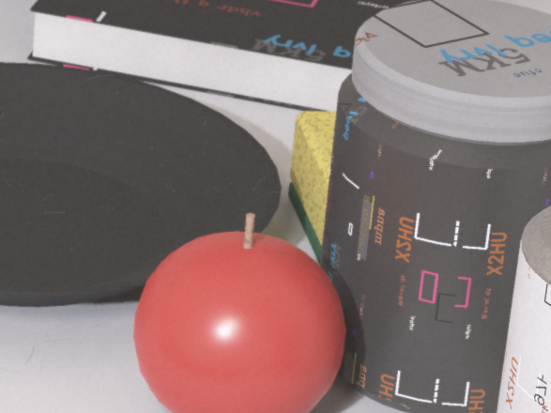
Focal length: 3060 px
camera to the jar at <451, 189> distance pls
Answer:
86.6 centimeters.
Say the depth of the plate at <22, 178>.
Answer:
101.5 centimeters.
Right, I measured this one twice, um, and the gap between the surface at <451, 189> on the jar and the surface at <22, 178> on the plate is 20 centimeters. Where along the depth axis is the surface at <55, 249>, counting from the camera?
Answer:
97.1 centimeters.
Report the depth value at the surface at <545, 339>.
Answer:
74 centimeters.
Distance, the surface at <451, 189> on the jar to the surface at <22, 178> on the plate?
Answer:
20 centimeters.
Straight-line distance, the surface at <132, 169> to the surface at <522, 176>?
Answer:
19.6 centimeters.
